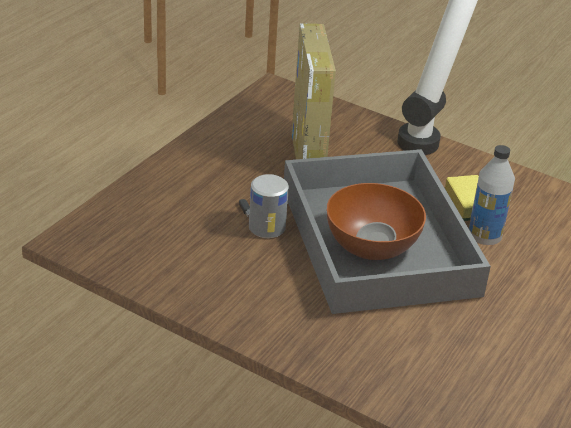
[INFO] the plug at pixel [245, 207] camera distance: 2.28 m
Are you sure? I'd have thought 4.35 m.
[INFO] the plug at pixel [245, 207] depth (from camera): 2.28 m
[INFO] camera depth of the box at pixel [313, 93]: 2.25 m
